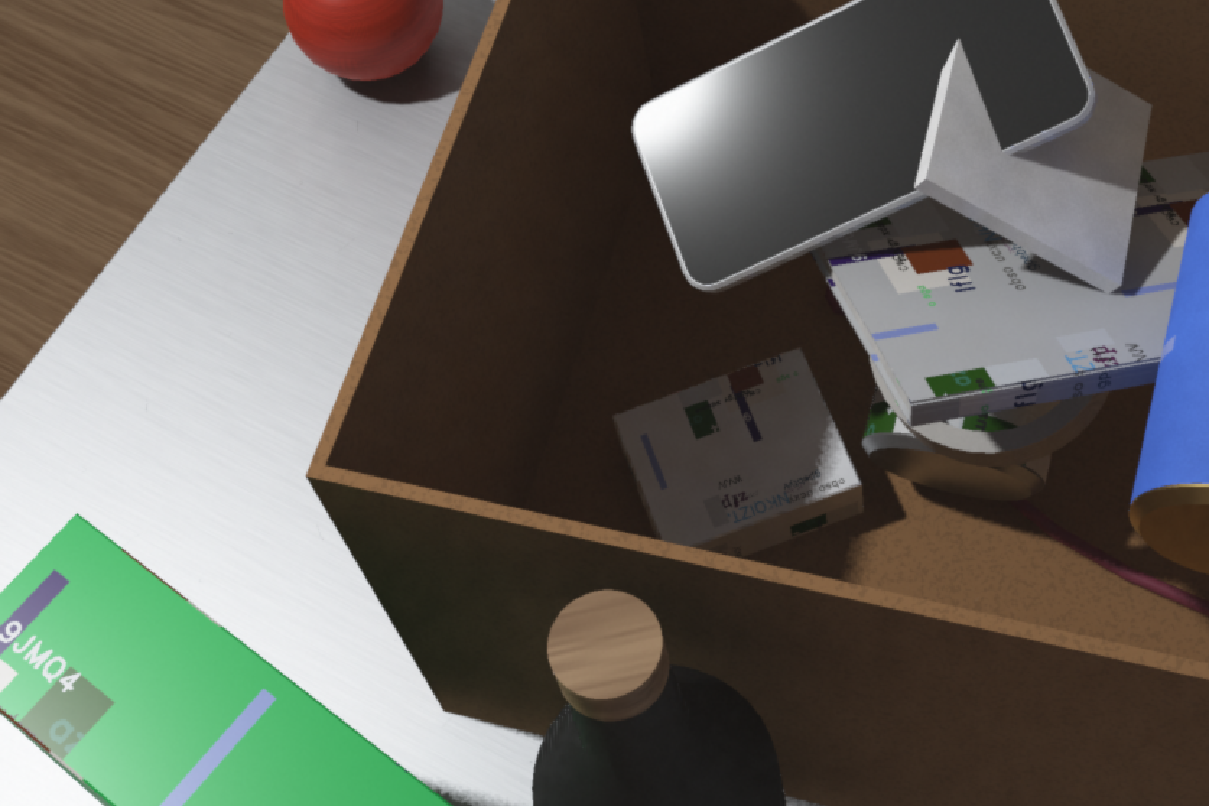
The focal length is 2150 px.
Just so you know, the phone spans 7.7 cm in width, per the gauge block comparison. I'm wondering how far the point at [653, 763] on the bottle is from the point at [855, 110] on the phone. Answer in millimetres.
269 mm
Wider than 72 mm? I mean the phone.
Yep
